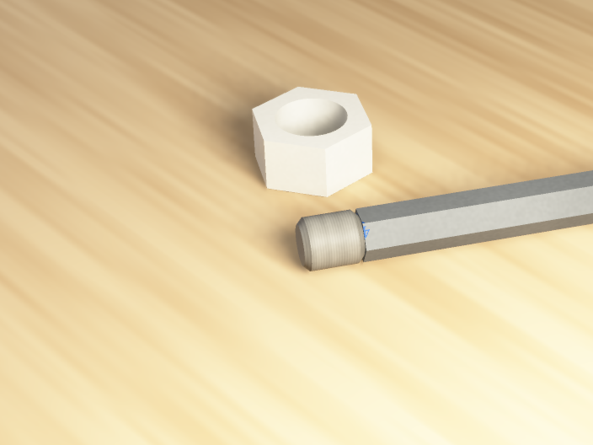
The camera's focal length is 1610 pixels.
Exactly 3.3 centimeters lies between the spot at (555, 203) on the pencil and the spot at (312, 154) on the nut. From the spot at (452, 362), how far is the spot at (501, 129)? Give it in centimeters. around 5.3 cm
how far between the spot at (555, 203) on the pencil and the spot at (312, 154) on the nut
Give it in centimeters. 3.3 cm
